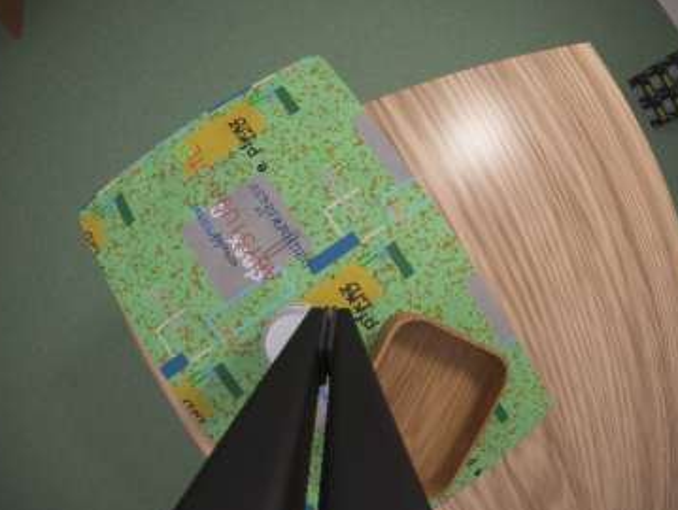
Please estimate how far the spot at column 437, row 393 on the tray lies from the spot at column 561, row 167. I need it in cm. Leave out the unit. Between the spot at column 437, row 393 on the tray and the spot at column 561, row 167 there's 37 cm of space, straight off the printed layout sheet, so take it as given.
37
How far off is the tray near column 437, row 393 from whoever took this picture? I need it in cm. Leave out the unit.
37
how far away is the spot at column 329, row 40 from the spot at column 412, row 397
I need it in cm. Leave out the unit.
137.5
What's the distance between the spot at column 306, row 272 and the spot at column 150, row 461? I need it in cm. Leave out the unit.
122.1
